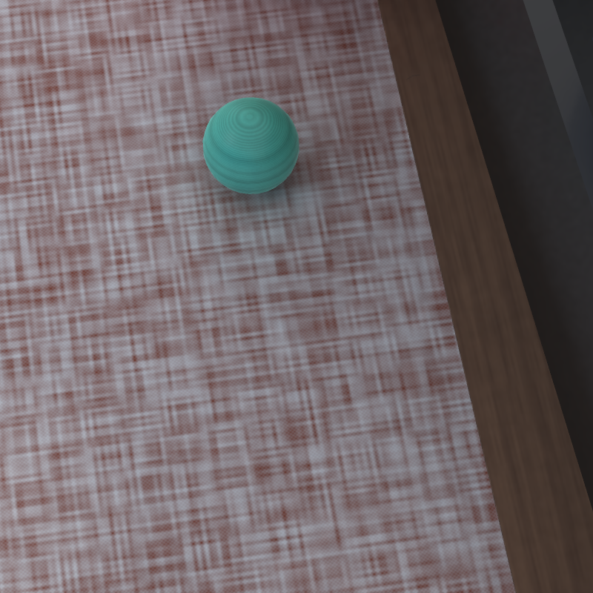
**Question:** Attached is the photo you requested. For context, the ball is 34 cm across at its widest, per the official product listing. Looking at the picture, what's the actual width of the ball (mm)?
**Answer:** Roughly 34mm. The 34 cm figure must have the wrong number or unit.

